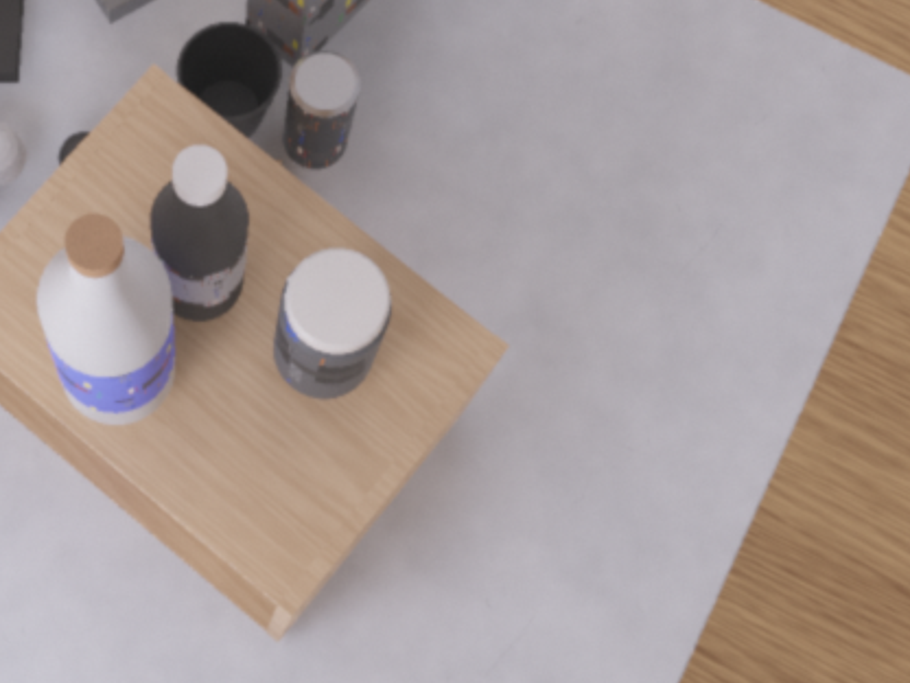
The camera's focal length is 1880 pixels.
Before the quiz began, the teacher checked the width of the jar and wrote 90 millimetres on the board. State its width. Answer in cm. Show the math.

Physical size ≈ 9.0 cm (as stated)
Answer: 9.0 cm
